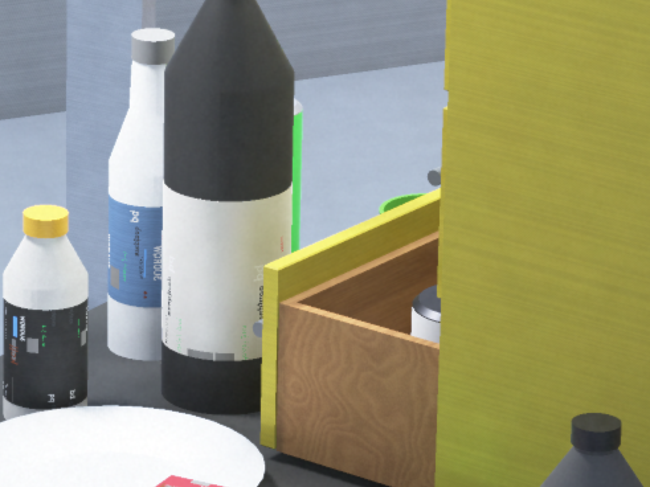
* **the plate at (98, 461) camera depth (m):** 3
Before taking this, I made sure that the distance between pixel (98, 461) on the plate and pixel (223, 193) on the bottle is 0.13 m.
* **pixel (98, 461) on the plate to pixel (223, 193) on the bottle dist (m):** 0.13
